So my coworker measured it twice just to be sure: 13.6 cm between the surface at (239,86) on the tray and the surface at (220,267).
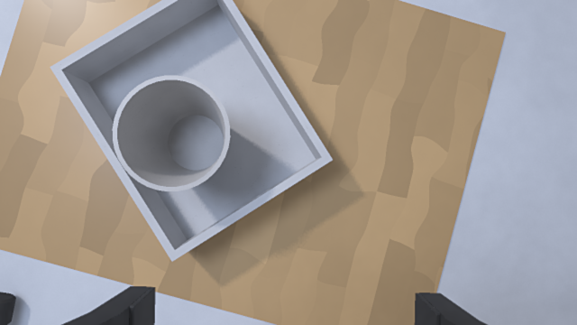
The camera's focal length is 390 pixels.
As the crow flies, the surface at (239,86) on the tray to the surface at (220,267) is 13.6 cm.
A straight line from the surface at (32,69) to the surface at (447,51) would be 31.4 cm long.
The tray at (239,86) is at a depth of 29.1 cm.
